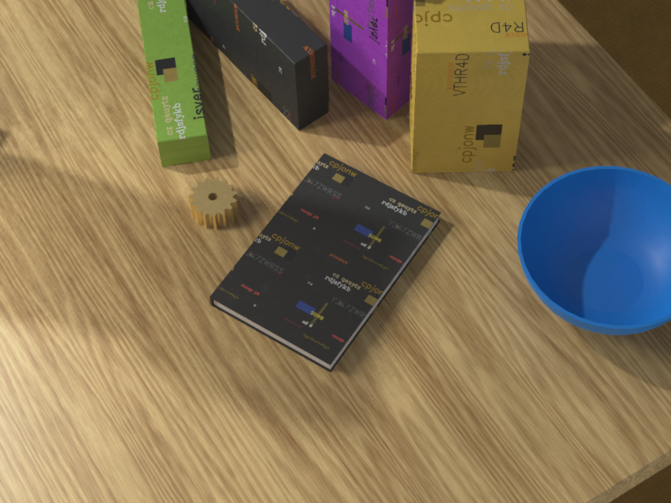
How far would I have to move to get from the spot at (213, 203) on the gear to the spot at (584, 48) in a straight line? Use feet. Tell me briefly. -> Looks like 1.3ft.
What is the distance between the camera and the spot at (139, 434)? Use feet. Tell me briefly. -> About 4ft.
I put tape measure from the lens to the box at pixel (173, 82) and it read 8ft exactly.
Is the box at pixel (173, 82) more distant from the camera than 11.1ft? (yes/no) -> no
